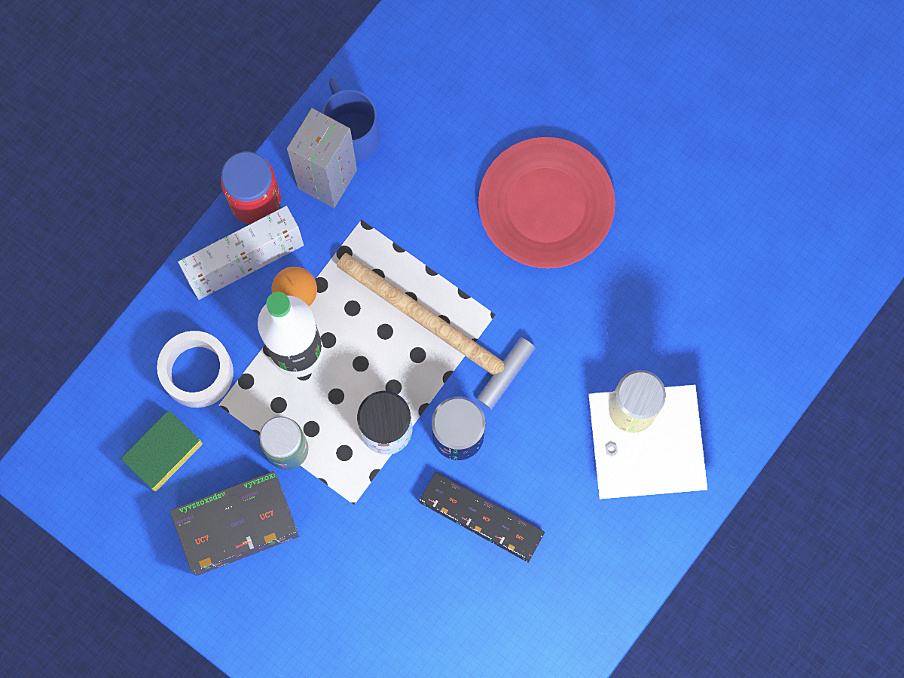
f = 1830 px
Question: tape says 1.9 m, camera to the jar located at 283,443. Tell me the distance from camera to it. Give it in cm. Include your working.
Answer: Depth = 190.0 cm (as stated)
So the depth is 190.0 cm.
